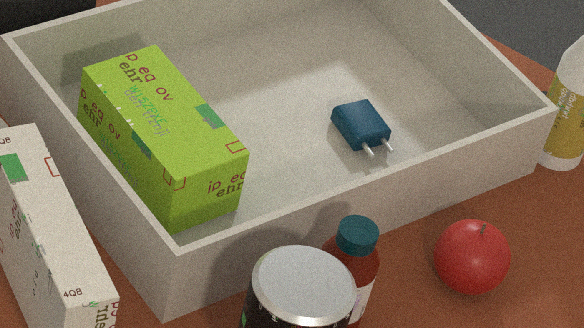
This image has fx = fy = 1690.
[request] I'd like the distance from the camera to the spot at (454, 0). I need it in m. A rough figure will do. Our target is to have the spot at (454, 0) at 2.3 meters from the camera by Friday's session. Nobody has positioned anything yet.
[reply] 3 meters
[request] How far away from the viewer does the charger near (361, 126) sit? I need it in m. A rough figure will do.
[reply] 1.4 meters
